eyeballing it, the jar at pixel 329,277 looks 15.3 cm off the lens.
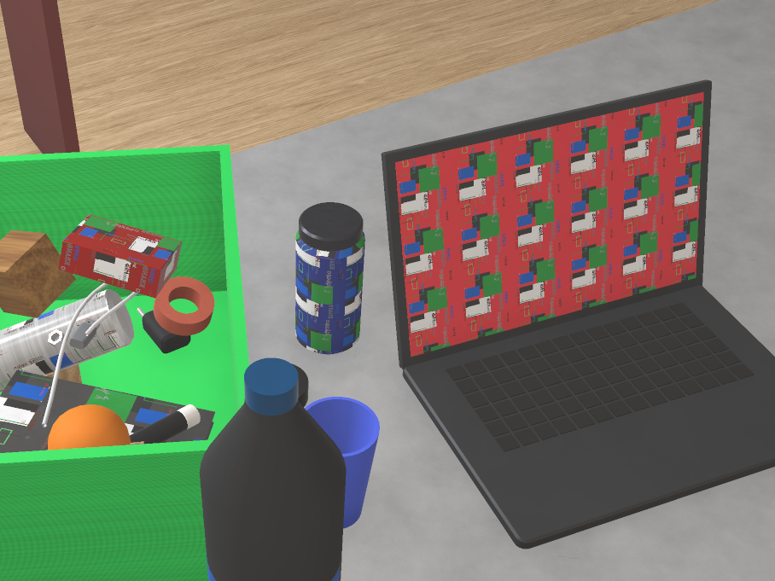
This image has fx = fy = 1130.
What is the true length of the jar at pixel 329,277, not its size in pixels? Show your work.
Depth ≈ 105.1 cm
Endpoints: (330, 202), (330, 353)
Apparent span = 353 - 202 = 151 px
Physical span = depth * apparent span / focal length = 105.1 * 151 / 1130 = 14.0 cm
